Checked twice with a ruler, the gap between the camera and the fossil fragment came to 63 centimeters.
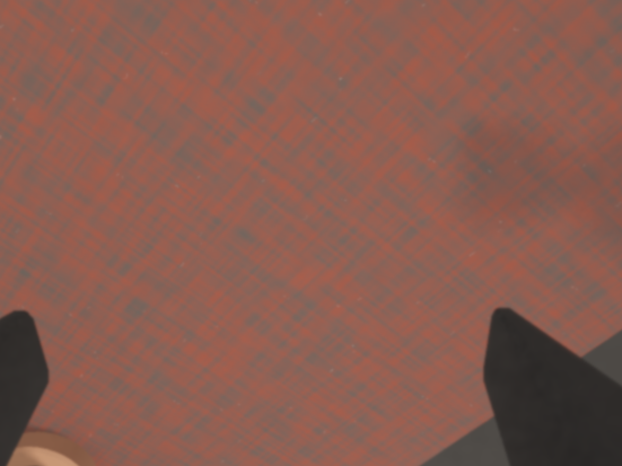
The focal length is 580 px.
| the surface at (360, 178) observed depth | 39 centimeters |
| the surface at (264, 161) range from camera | 39 centimeters |
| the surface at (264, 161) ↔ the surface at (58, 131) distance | 14 centimeters |
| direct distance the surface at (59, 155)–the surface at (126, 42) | 10 centimeters |
